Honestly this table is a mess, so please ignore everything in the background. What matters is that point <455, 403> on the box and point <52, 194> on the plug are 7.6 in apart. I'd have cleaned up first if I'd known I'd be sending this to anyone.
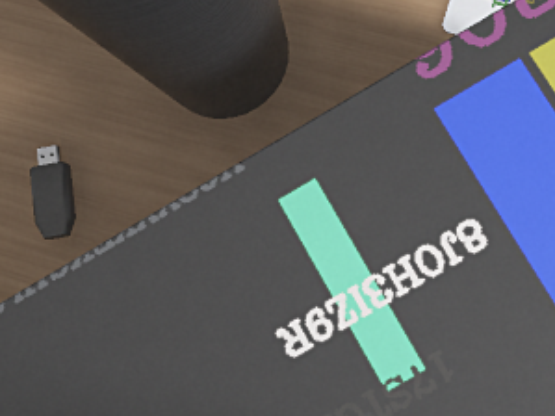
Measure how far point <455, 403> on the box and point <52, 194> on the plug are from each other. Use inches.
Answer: Straight line: 7.6 in.
